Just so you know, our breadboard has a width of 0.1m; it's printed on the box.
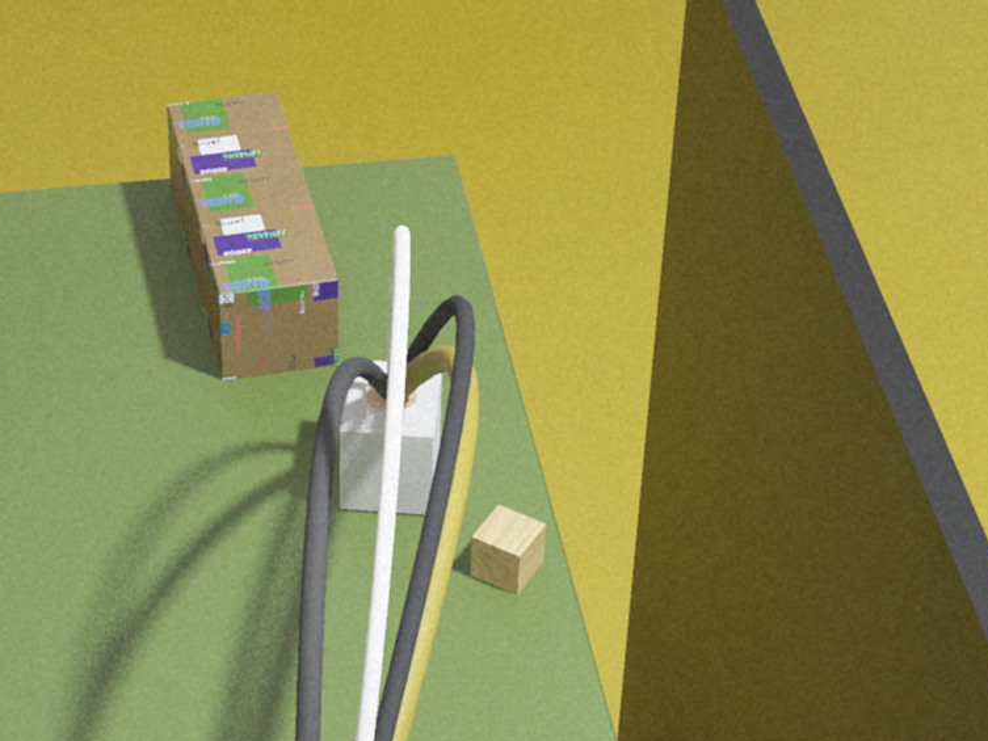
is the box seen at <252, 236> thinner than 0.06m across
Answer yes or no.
no

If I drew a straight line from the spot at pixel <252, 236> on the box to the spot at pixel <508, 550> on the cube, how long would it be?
0.27m

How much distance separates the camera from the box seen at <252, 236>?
1.71m

